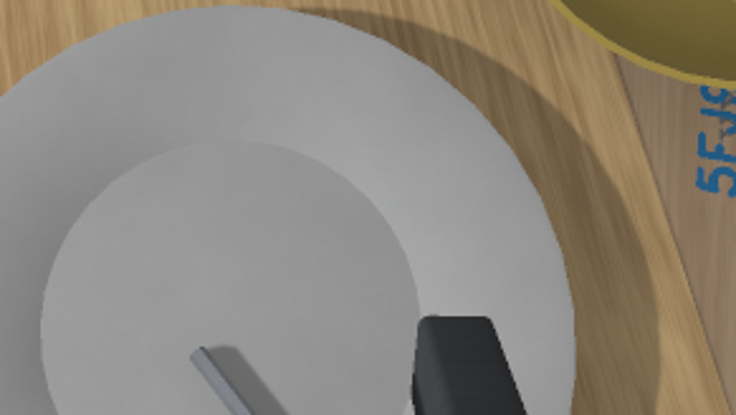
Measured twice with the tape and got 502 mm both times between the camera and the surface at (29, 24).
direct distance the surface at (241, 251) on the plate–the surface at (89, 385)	92 mm
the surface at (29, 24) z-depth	502 mm
